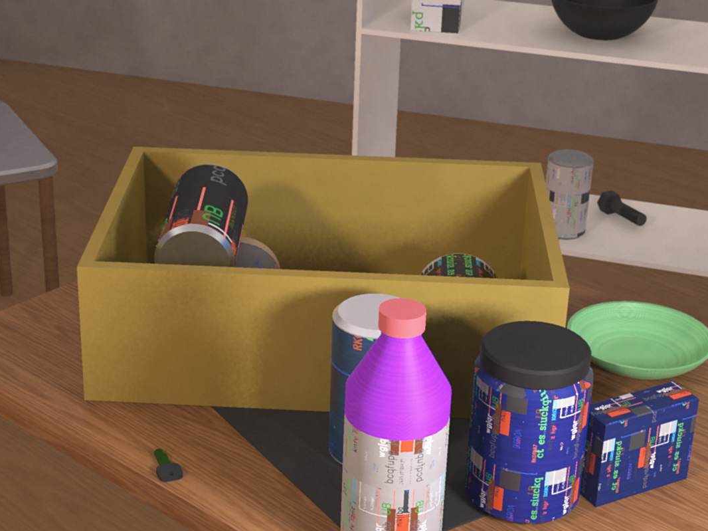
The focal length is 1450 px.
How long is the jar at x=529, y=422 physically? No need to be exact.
14 centimetres
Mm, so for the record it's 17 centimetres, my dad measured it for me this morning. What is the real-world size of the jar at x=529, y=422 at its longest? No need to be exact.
17 centimetres
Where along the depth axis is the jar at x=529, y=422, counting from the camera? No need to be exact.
117 centimetres
